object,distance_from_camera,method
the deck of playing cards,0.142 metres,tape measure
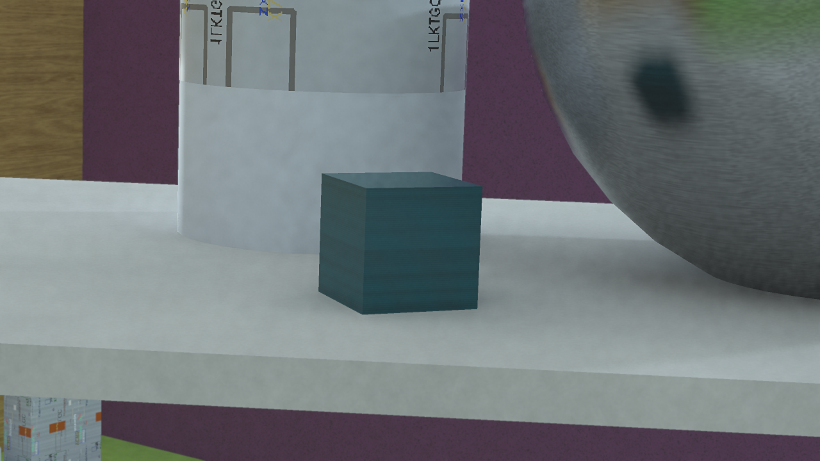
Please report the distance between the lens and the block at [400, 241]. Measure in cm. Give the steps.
True size ≈ 3.5 cm
Opposite edges: (319, 241), (479, 245)
Apparent size = √((479 - 319)² + (245 - 241)²) = 160 px
Focal length ≈ 1610 px
Depth = focal length × true size / apparent size = 1610 × 3.5 / 160 = 35.2 cm
